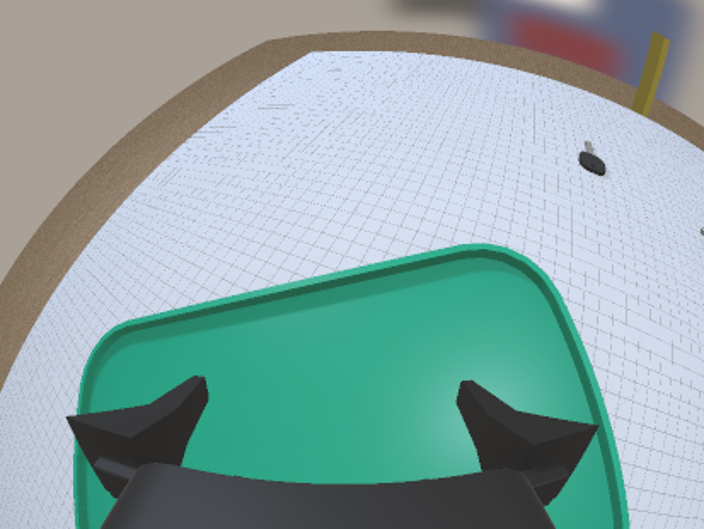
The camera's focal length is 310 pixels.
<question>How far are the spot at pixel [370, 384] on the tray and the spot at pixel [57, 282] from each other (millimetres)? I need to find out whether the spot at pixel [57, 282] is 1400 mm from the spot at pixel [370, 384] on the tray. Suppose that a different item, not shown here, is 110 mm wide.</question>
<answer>Approx. 2732 millimetres</answer>
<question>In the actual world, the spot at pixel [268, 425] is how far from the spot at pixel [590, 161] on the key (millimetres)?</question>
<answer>Approx. 293 millimetres</answer>
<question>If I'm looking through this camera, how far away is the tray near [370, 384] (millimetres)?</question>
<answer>Approx. 125 millimetres</answer>
